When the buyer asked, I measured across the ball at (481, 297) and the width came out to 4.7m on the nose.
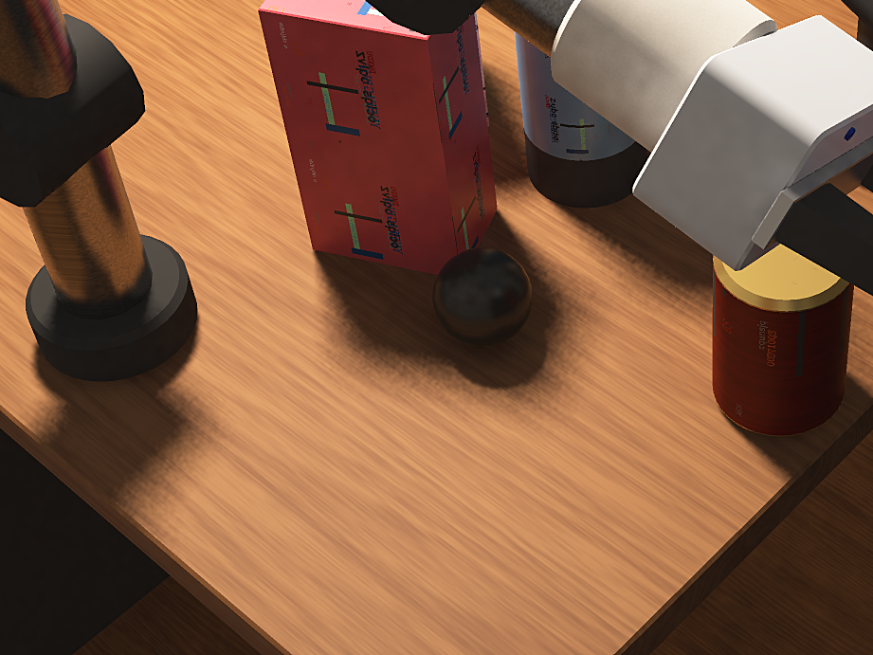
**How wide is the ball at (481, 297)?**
That 4.7m doesn't fit this picture. I'd estimate 0.06m.

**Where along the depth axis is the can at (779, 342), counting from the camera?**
0.92m

